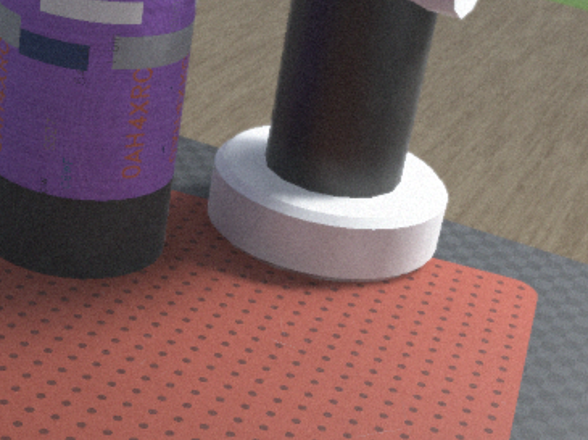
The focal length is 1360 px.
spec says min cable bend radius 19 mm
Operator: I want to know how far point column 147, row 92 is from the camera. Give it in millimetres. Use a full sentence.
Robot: Point column 147, row 92 is at a depth of 588 mm.
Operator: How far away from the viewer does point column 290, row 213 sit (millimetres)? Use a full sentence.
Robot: The depth of point column 290, row 213 is 640 mm.
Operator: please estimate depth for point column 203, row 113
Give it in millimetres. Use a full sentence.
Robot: Measured from the camera, point column 203, row 113 is 3432 mm away.
